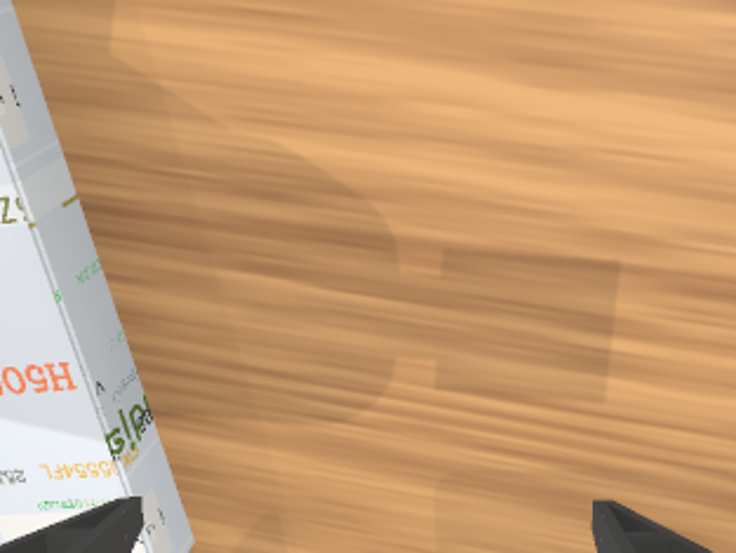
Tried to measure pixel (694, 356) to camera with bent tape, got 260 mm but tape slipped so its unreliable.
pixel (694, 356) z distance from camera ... 202 mm.
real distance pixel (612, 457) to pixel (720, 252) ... 52 mm.
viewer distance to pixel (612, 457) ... 217 mm.
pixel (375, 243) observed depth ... 210 mm.
